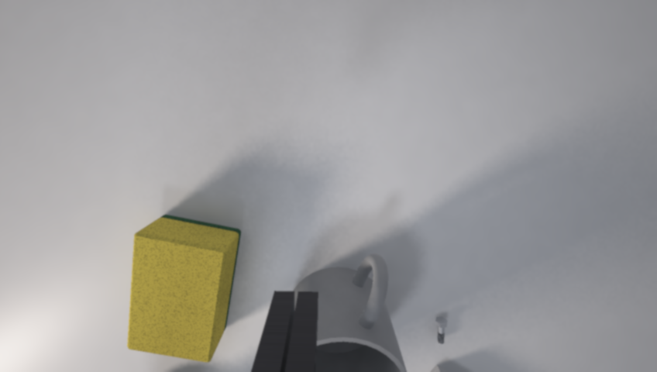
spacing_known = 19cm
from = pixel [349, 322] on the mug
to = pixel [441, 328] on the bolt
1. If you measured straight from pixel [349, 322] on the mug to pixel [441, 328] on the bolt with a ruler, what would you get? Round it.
19cm
